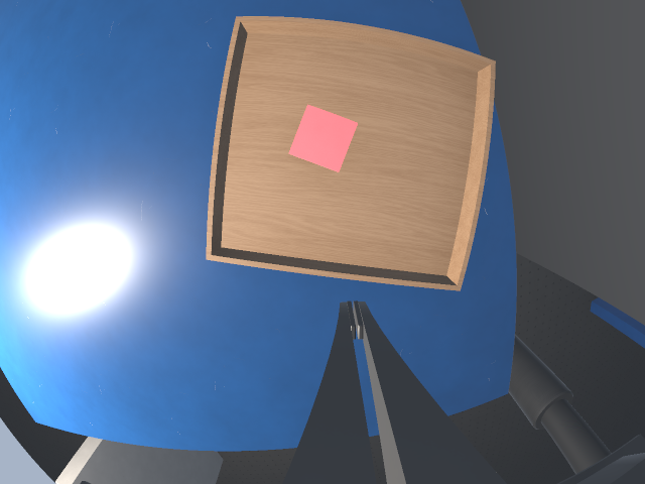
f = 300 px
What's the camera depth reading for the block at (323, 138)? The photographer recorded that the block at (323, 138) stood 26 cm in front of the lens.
26 cm.
